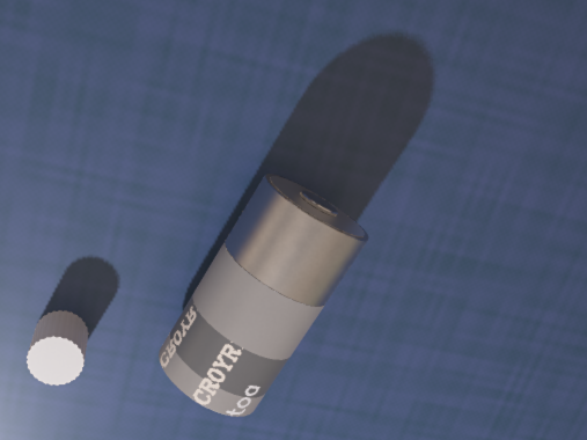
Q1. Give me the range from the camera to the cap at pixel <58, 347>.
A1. Looks like 0.196 metres.

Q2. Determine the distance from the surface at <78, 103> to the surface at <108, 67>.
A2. Looks like 0.013 metres.

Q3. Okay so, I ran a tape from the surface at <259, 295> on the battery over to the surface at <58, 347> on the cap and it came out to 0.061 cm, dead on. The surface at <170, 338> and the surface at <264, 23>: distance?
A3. Estimated: 0.091 metres.

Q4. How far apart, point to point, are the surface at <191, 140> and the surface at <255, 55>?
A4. It comes to 0.029 metres.

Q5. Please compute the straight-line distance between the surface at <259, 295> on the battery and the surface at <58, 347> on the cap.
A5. 0.061 cm can't be right. It looks like about 0.061 metres.

